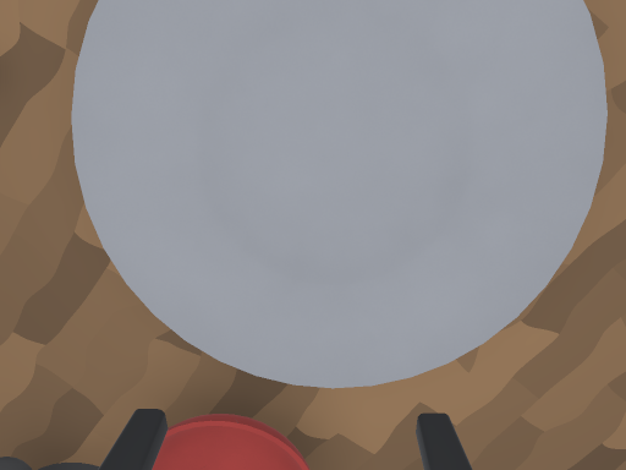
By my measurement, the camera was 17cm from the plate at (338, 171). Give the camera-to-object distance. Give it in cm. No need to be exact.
17

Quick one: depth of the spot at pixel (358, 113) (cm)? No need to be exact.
16

